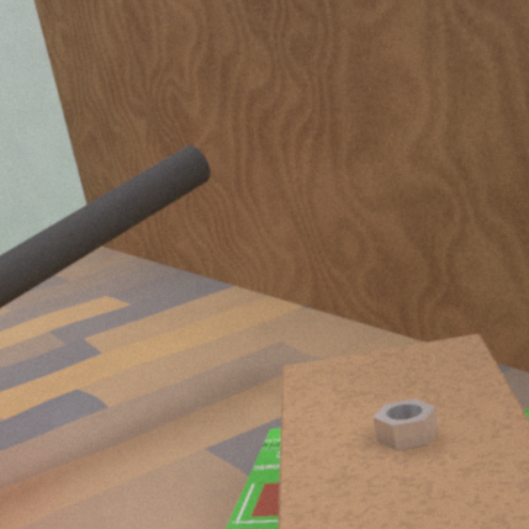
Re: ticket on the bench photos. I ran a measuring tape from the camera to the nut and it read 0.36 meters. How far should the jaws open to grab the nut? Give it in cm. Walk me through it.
Distance ≈ 36.0 cm (as stated)
Opposite edges: (375, 429), (437, 419)
Apparent size = √((437 - 375)² + (429 - 419)²) = 63 px
Focal length ≈ 920 px
Actual size = distance · apparent size / focal length = 36.0 · 63 / 920 = 2.5 cm
